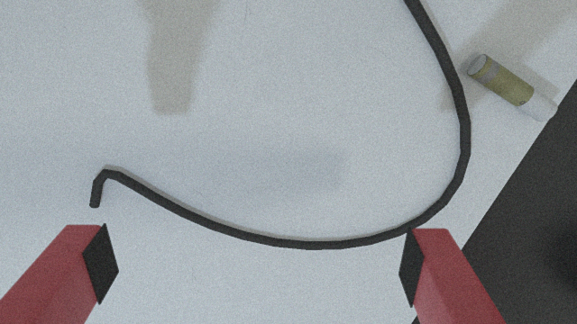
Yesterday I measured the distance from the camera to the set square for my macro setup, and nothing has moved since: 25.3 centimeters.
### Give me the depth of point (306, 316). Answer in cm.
Around 24.2 centimetres

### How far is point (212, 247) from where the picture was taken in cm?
Around 21 centimetres

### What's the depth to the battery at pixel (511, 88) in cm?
Around 15.5 centimetres

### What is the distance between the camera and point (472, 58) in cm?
Around 15.9 centimetres

